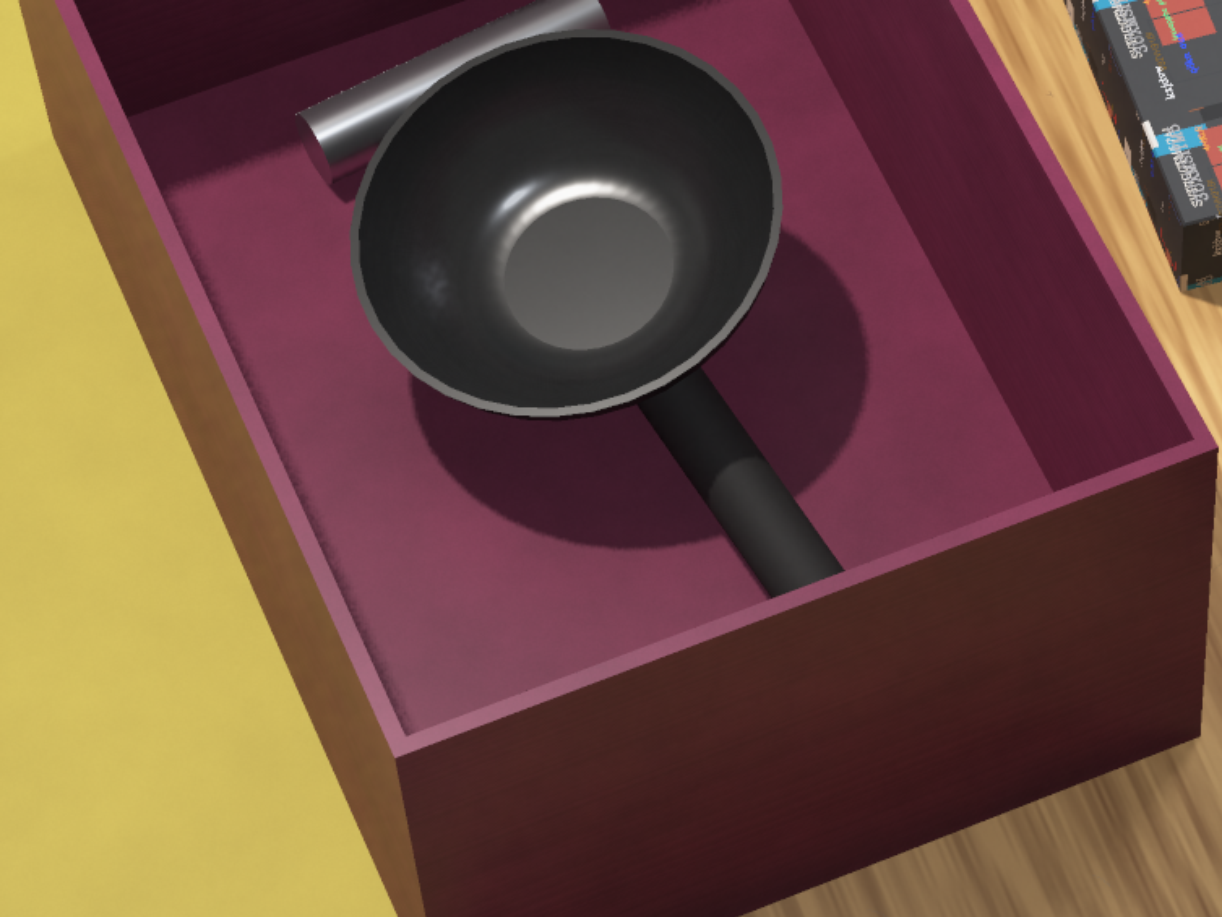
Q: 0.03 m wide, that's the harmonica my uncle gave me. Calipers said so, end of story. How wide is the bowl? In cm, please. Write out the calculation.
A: Distance ~ 174.8 cm
Edge pixels: (351, 224), (779, 224)
Apparent span = 779 - 351 = 428 px
Focal length ~ 5330 px
Physical span = distance * apparent span / focal length = 174.8 * 428 / 5330 = 14.0 cm
